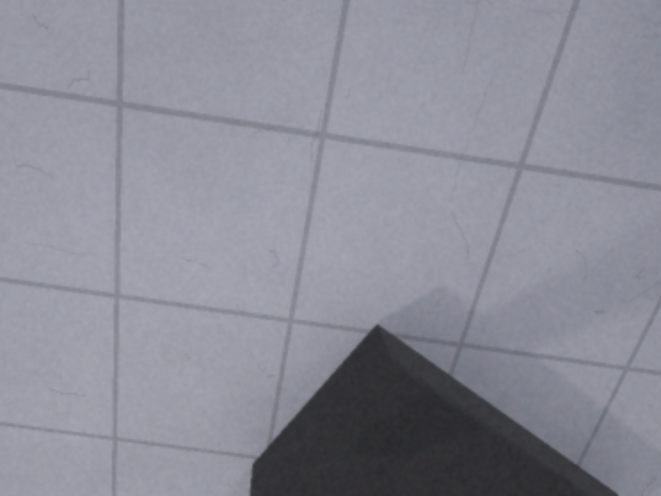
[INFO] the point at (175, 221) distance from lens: 12.4 centimetres
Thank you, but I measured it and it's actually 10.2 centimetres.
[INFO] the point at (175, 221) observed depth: 10.2 centimetres
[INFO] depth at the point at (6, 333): 10.4 centimetres
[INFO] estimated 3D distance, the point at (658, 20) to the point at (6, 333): 14.2 centimetres
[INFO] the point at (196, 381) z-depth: 11.2 centimetres
